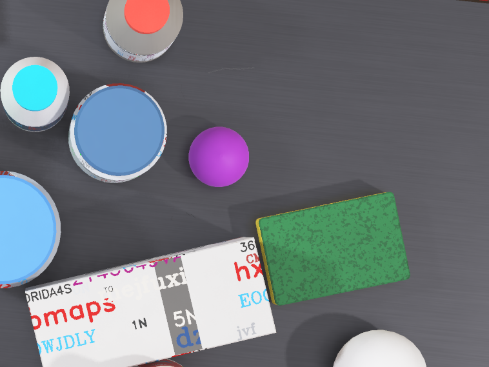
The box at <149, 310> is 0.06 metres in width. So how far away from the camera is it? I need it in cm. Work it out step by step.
Actual span ≈ 6.0 cm (given)
Edges: (138, 261), (161, 359)
Apparent span = √((161 - 138)² + (359 - 261)²) = 101 px
Focal length ≈ 2320 px
Depth = focal length · actual span / apparent span = 2320 · 6.0 / 101 = 137.8 cm
